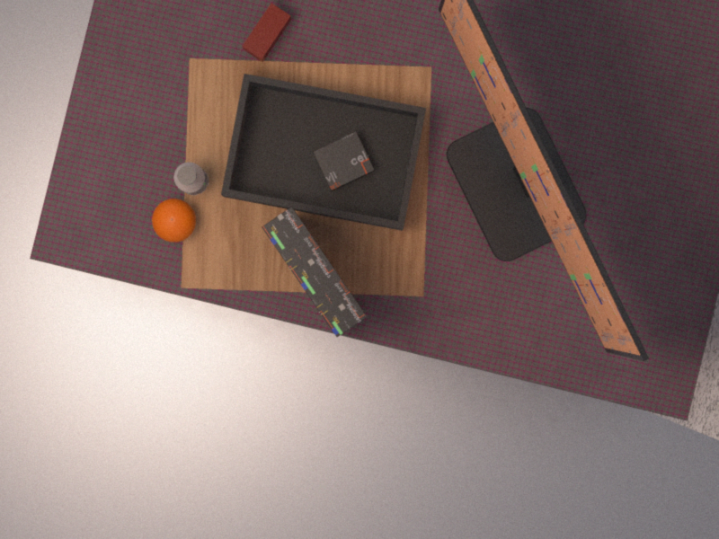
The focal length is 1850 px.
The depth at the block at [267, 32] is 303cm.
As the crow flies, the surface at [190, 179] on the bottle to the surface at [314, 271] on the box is 29cm.
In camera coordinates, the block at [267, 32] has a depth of 303cm.
